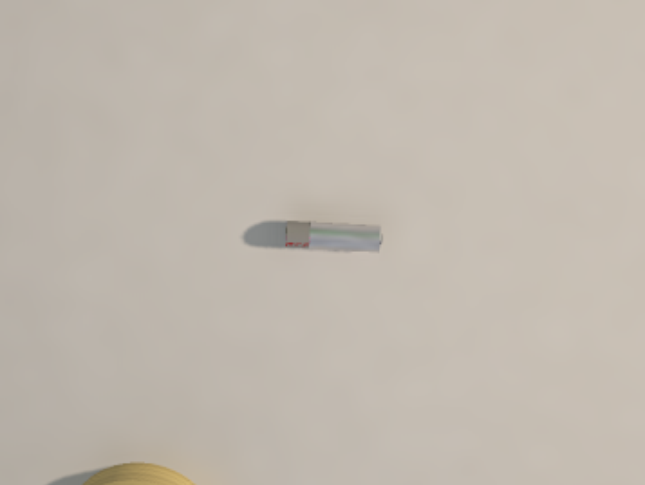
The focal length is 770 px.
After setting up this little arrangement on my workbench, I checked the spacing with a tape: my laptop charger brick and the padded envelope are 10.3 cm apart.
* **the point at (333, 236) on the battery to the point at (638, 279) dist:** 17.3 cm
